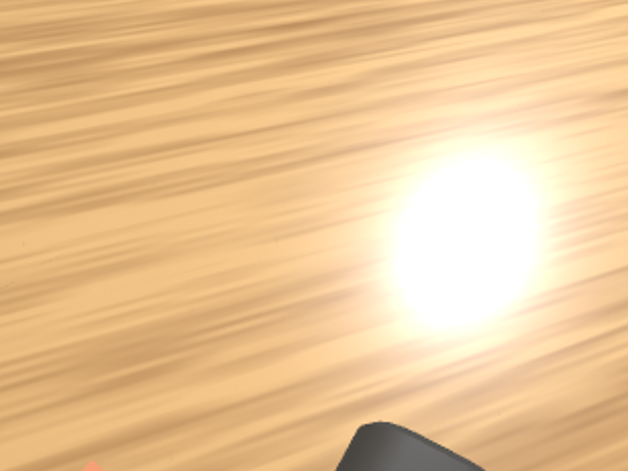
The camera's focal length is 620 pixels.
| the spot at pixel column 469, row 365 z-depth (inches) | 8 |
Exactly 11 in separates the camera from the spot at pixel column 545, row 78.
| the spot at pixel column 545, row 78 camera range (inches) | 11 |
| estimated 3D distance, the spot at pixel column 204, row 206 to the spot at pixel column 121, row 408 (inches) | 3 |
